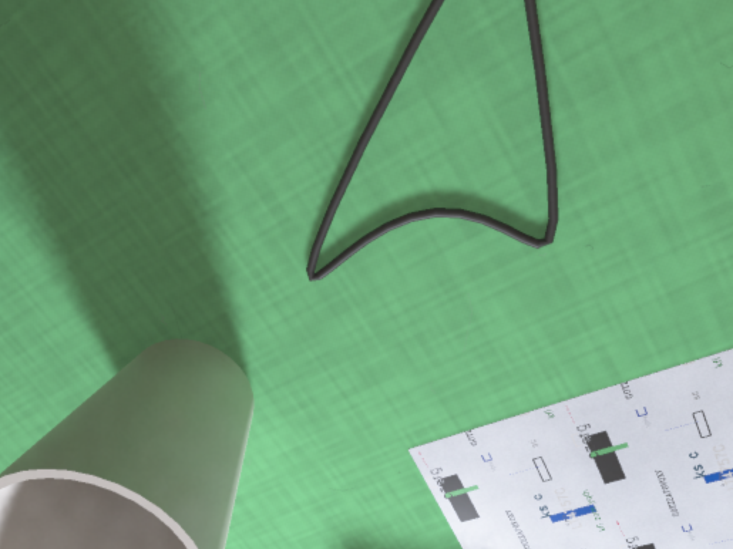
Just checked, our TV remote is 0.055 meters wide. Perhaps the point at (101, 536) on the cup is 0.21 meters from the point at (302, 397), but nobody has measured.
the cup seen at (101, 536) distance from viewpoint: 0.231 meters
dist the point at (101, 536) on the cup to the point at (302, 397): 0.087 meters
